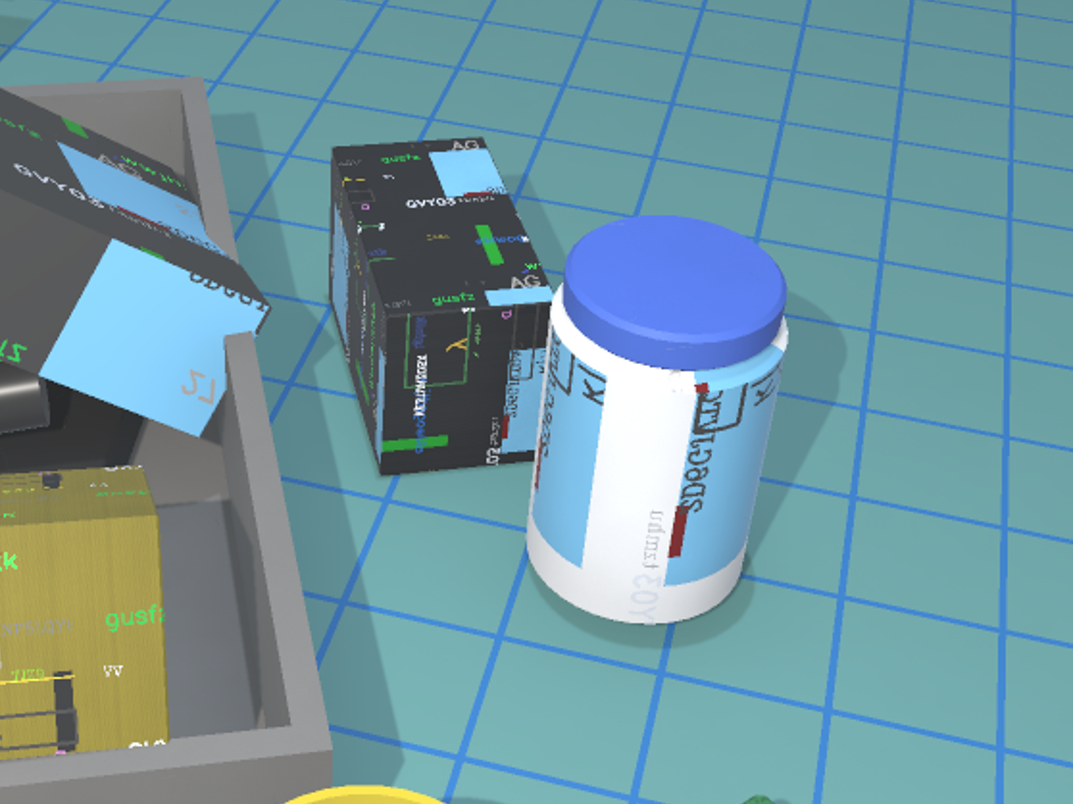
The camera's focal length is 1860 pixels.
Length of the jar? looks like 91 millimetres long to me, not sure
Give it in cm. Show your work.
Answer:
Depth: about 66.4 cm
Edge pixels: (610, 617), (690, 217)
Size in the image = sqrt((690 - 610)^2 + (617 - 217)^2) = 408 px
True size = depth * size in the image / focal length = 66.4 * 408 / 1860 = 14.6 cm
